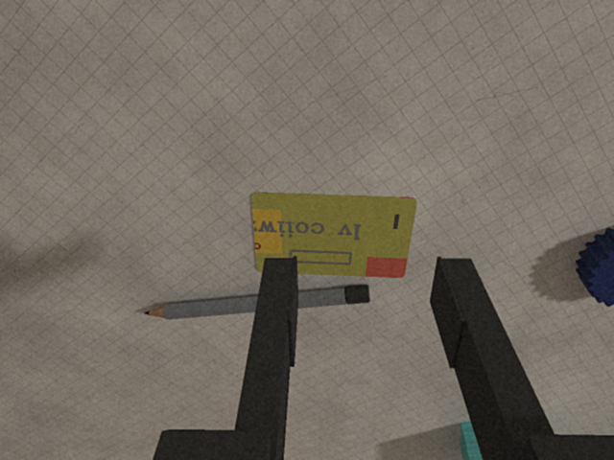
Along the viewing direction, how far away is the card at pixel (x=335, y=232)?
245 mm
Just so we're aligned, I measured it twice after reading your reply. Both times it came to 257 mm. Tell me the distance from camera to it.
257 mm
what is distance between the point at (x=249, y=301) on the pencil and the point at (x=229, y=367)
80 mm
